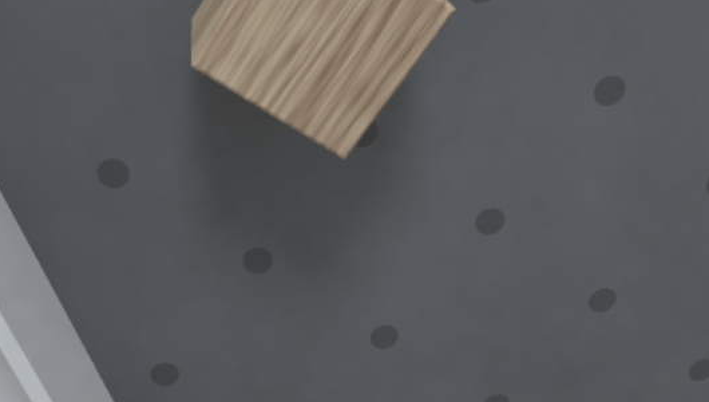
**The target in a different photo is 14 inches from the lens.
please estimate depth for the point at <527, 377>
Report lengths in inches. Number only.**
11

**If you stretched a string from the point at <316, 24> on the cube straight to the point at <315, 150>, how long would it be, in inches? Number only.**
2.3

